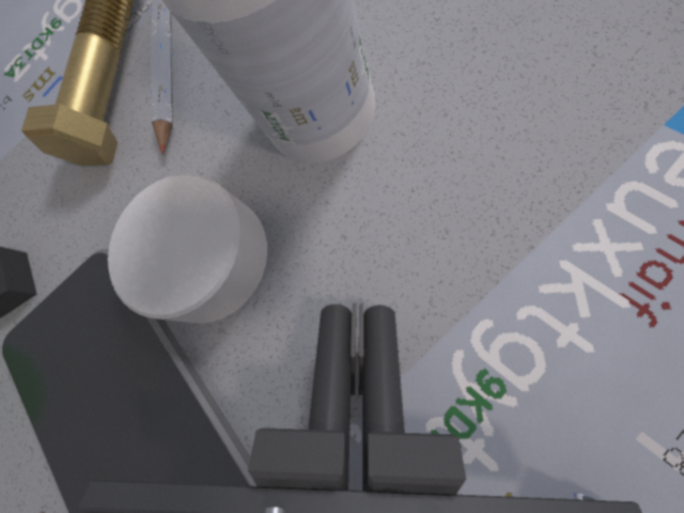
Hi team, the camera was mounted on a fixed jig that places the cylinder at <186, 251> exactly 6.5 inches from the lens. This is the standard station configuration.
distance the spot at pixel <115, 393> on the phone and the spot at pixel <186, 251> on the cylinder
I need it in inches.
3.2 inches
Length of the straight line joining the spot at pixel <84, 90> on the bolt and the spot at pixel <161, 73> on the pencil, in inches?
1.7 inches
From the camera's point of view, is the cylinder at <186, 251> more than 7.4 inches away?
no
